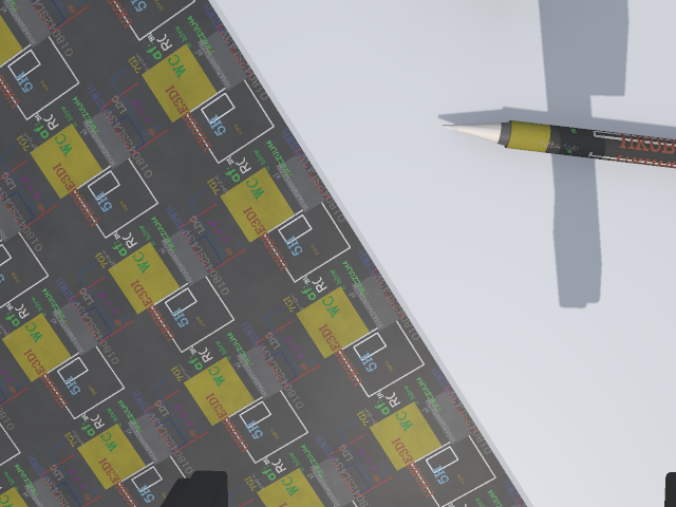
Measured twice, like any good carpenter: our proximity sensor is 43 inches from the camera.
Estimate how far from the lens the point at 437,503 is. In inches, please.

~36.5 inches

